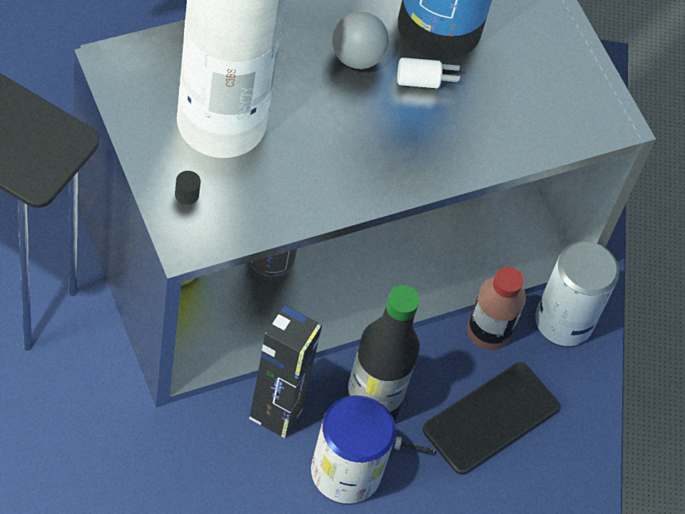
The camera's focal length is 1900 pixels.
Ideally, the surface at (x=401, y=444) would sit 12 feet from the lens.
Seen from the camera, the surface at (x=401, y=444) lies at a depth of 7 feet.
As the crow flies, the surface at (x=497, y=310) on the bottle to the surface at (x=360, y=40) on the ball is 1 foot.
